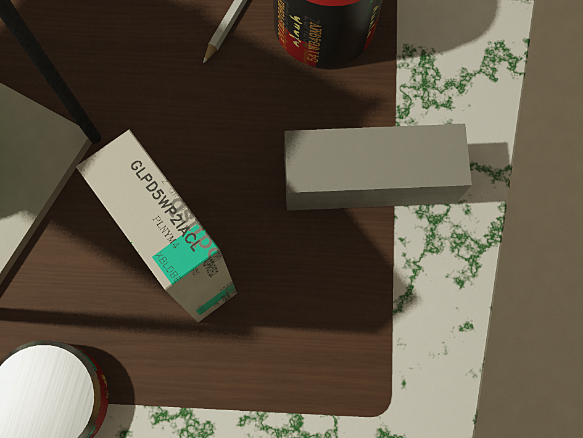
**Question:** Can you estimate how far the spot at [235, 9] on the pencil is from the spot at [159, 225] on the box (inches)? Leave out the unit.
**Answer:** 11.2

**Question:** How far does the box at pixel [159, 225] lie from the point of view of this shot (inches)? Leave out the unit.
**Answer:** 17.4

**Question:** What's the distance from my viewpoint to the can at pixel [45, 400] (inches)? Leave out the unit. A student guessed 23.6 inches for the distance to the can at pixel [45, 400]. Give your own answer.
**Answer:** 22.1

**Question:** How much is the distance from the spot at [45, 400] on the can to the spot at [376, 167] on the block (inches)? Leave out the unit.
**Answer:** 11.5

